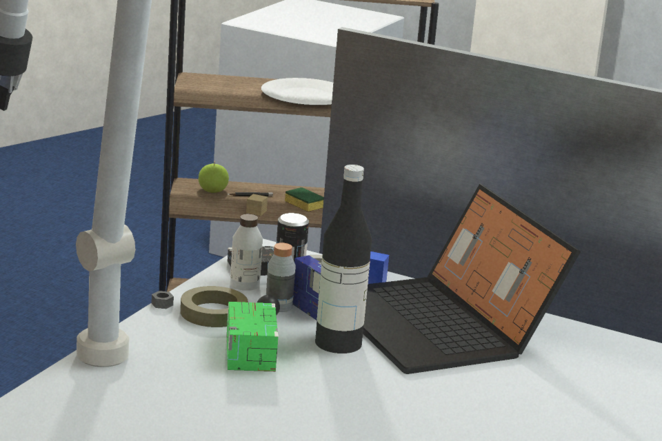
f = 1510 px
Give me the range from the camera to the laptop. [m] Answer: 2.57 m
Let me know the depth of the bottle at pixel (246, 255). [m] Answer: 2.58 m
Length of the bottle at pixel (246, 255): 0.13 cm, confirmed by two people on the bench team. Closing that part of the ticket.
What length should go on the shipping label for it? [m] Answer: It looks closer to 0.13 m, so I'd double-check that 0.13 cm.
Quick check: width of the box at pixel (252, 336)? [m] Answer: 0.08 m
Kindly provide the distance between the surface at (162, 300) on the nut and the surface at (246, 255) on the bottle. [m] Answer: 0.17 m
